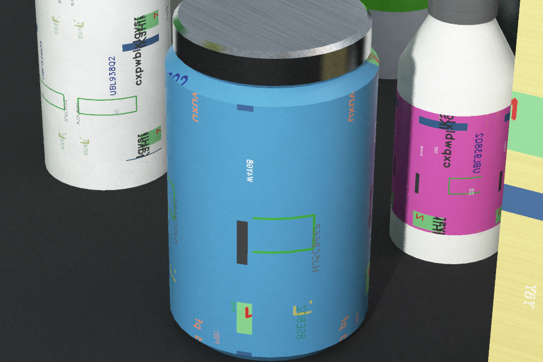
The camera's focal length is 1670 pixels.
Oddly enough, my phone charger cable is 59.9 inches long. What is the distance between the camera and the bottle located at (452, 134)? ~28.2 inches
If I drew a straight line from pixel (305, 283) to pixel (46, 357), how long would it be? ~4.4 inches
